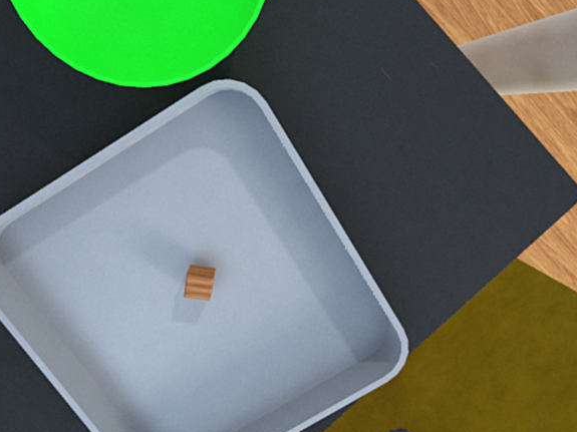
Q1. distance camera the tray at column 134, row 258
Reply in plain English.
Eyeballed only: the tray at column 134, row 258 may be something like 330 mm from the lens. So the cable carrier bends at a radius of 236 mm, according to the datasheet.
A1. The tray at column 134, row 258 has a depth from the camera of 406 mm.

